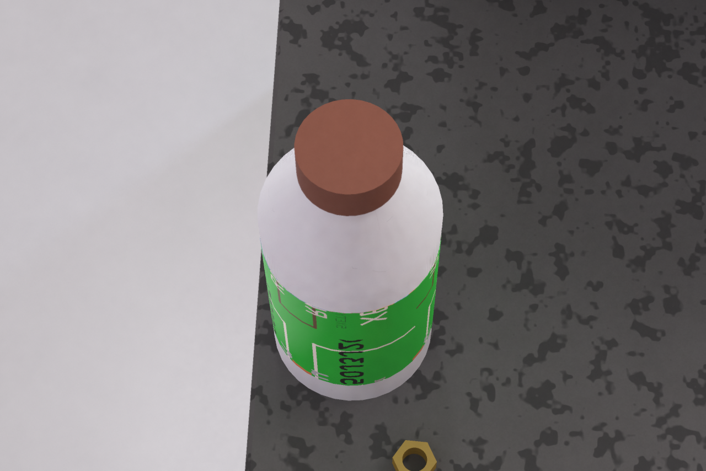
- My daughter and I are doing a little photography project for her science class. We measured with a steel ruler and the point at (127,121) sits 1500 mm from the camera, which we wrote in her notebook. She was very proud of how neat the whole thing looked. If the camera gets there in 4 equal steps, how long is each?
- That comes to 375 mm.
